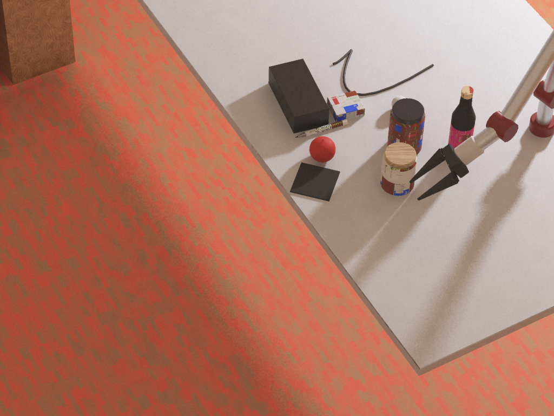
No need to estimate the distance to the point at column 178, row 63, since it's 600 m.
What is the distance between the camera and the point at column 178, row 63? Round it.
Roughly 595 cm. The 600 m figure must have the wrong number or unit.
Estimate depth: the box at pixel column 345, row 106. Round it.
460 cm
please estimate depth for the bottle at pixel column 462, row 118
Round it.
441 cm
